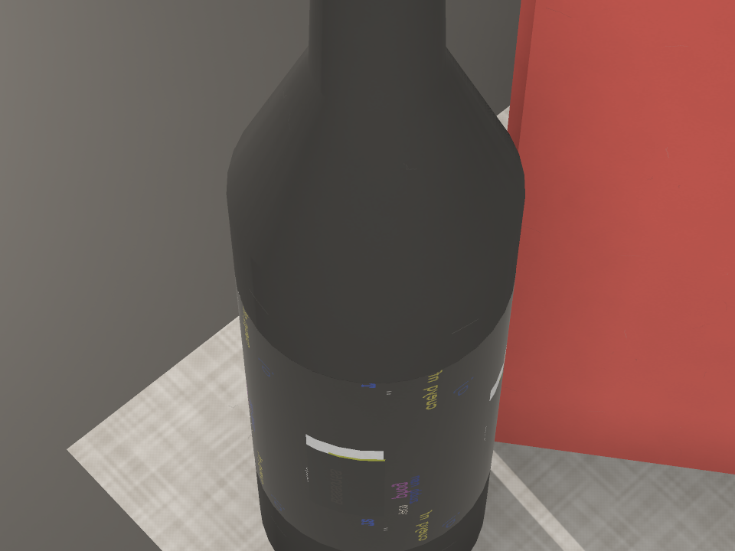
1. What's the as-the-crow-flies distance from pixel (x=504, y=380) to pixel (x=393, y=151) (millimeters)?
193
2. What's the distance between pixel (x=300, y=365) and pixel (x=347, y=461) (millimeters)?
49
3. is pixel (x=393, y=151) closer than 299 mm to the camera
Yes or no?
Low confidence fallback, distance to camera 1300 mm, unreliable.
no
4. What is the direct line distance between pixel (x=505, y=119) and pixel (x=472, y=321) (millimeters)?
251
